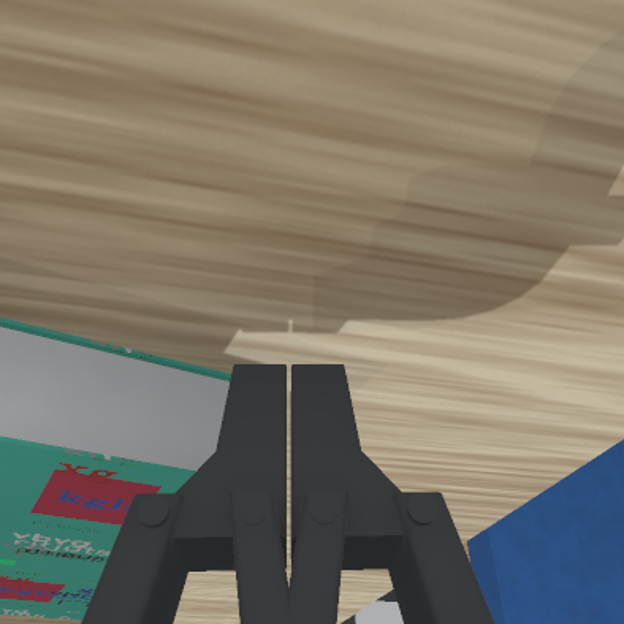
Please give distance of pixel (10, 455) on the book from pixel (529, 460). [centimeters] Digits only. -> 14.7
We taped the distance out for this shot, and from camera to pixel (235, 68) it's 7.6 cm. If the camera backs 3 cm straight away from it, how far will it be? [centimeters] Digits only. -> 10.6
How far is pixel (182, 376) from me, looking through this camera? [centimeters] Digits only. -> 13.4
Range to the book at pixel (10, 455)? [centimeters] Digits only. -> 11.3
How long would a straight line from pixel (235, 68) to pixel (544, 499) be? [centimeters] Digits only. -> 159.3
